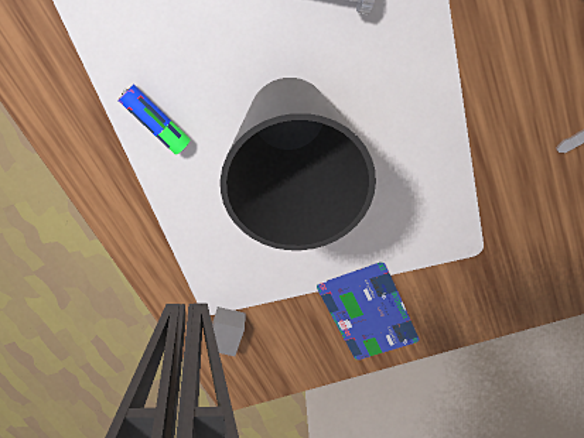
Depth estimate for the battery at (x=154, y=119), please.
~11.4 inches
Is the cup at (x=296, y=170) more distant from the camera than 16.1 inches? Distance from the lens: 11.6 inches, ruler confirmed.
no
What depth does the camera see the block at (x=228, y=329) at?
~14.8 inches
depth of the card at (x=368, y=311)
~15.5 inches
